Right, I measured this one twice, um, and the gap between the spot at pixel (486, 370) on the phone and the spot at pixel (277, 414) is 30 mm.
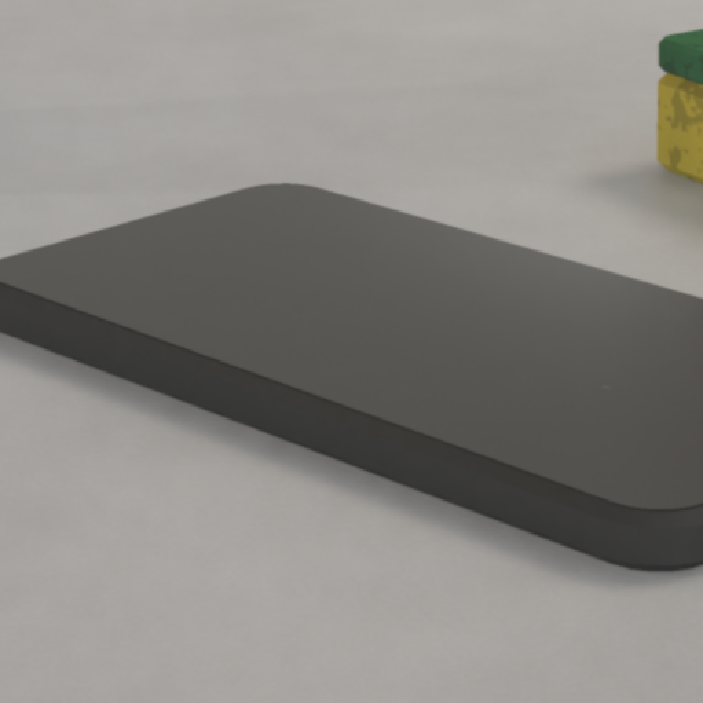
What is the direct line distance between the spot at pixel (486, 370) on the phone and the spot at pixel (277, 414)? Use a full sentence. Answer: From the spot at pixel (486, 370) on the phone to the spot at pixel (277, 414) it is 30 mm.
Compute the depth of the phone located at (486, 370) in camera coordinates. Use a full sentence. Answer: The z-distance from the camera to the phone located at (486, 370) is 416 mm.
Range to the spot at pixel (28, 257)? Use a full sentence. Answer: Relative to the camera, the spot at pixel (28, 257) sits at a depth of 469 mm.
